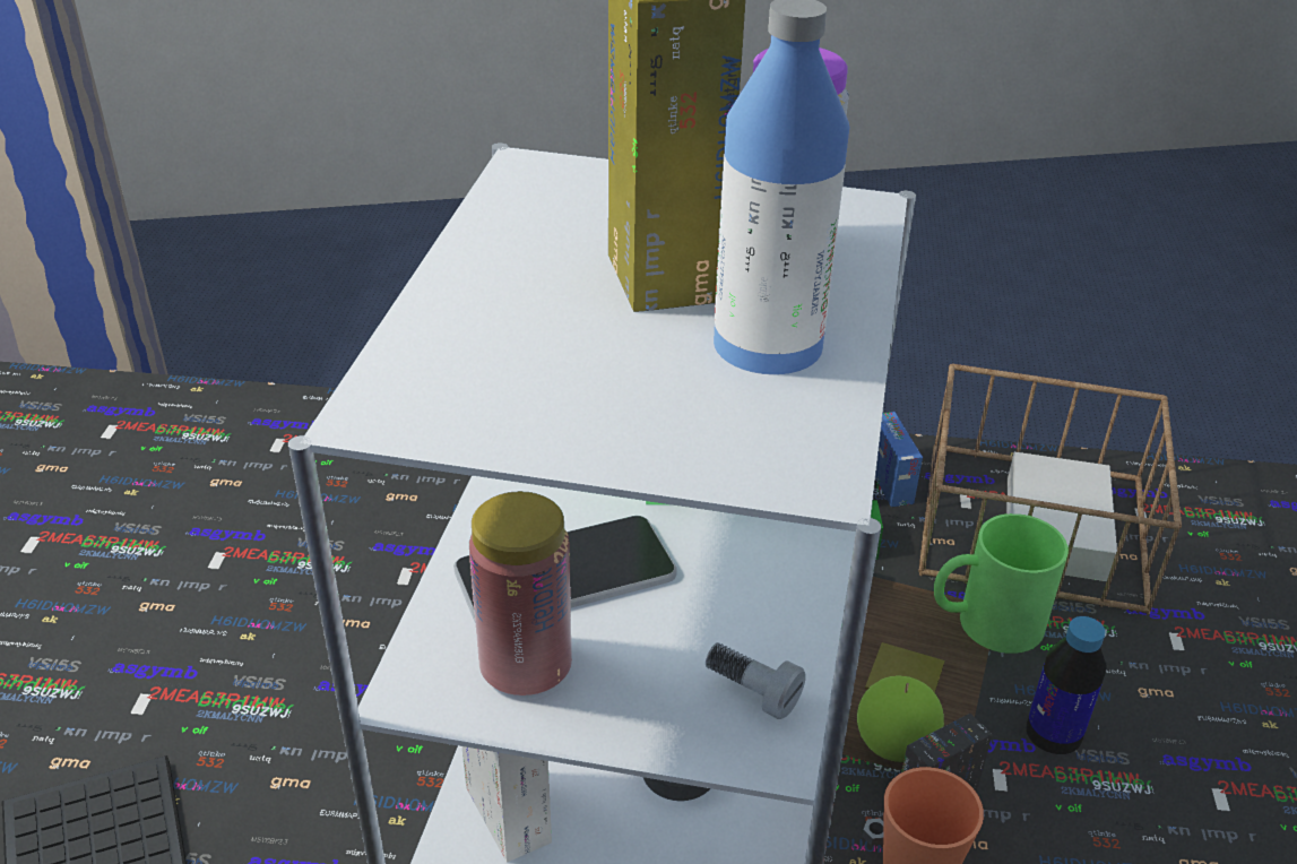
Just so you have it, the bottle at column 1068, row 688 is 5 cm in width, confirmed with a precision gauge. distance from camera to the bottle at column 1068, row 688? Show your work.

Actual size ≈ 5.0 cm (from the question)
Endpoints: (1041, 675), (1097, 694)
Size in pixels = √((1097 − 1041)² + (694 − 675)²) = 59 px
Focal length ≈ 1340 px
Distance = focal length × actual size / size in pixels = 1340 × 5.0 / 59 = 113.6 cm
